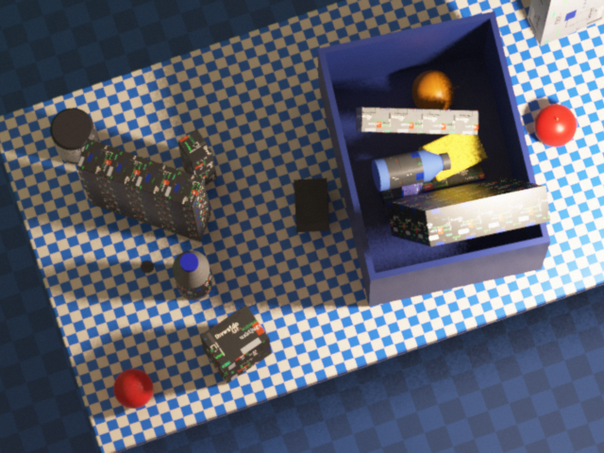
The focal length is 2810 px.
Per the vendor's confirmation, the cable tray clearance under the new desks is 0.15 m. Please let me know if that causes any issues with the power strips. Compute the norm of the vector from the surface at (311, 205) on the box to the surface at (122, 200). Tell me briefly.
Just about 0.32 m.

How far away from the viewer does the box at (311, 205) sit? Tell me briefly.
It's 4.73 m away.

